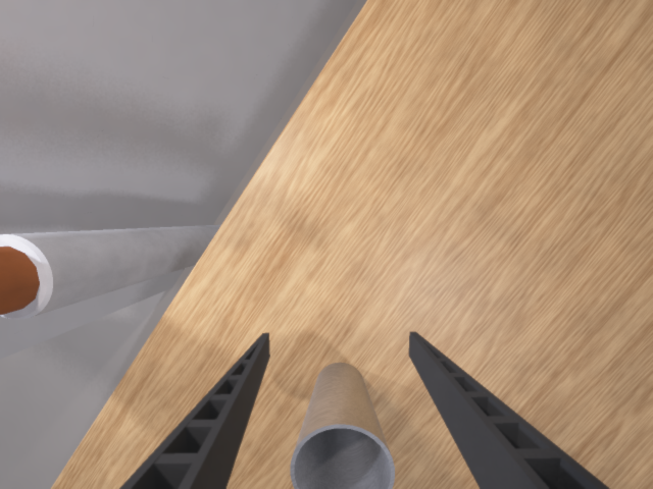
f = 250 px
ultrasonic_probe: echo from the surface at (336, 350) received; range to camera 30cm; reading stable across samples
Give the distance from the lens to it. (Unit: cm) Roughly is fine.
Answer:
30cm.
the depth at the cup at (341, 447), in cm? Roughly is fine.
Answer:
26cm.
